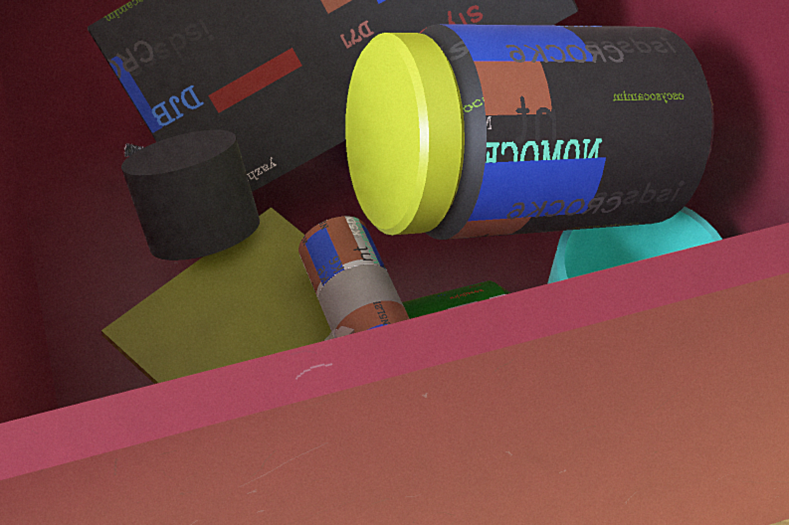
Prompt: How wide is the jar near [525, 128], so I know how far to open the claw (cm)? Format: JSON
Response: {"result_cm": 6.7}

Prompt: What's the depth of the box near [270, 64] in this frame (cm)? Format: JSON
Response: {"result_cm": 44.5}

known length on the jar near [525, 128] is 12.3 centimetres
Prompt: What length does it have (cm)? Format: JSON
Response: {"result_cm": 12.3}

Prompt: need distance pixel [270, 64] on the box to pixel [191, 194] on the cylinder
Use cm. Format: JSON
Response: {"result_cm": 9.5}

